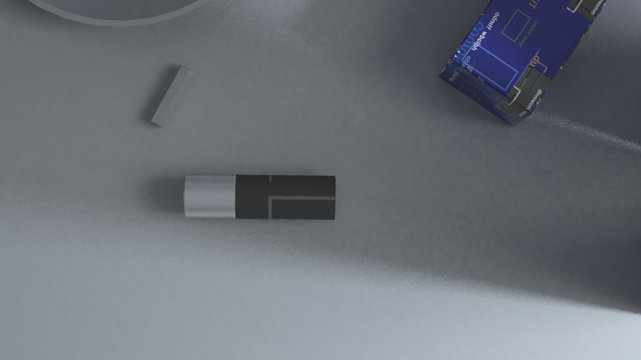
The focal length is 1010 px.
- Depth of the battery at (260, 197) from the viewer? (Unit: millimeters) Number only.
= 463
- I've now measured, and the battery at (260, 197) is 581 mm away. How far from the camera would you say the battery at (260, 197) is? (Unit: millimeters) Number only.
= 581
